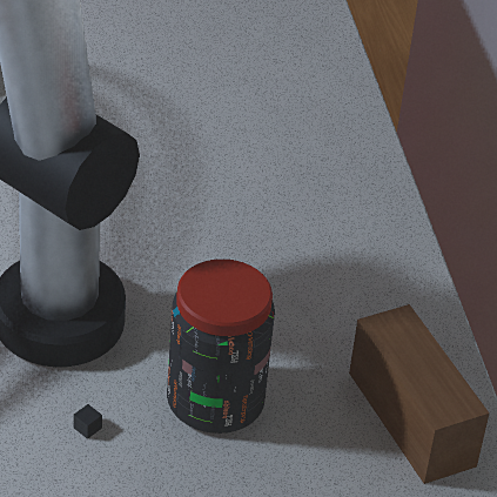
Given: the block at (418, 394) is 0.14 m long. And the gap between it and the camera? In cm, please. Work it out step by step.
Physical size = 14.0 cm (your figure)
Endpoints: (367, 316), (469, 468)
Apparent size = √((469 − 367)² + (468 − 316)²) = 183 px
Focal length ≈ 1880 px
Depth = focal length × physical size ÷ apparent size = 1880 × 14.0 ÷ 183 = 143.8 cm
